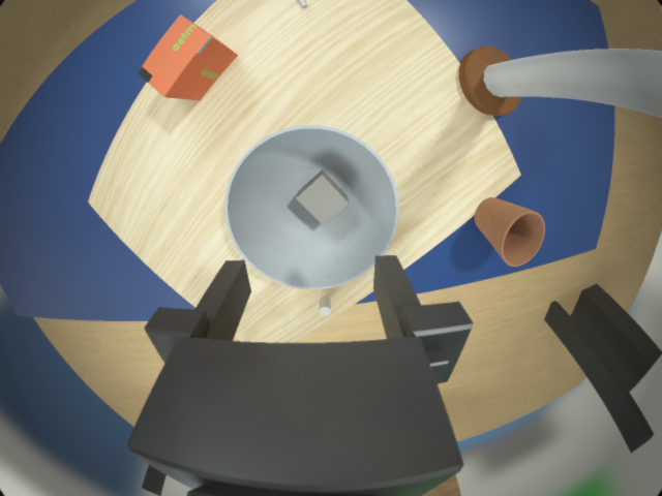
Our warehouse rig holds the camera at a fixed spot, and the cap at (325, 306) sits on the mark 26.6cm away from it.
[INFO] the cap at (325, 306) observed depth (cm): 26.6
